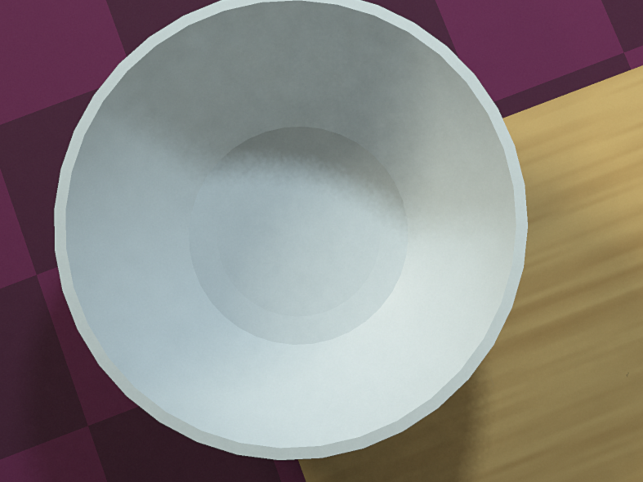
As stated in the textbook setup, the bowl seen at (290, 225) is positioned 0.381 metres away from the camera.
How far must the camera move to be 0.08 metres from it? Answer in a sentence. That would be 0.301 metres.
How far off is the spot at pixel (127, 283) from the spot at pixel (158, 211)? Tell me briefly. Straight line: 0.031 metres.
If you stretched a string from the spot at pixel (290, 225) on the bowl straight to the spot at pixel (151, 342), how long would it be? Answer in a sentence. I get 0.07 metres.
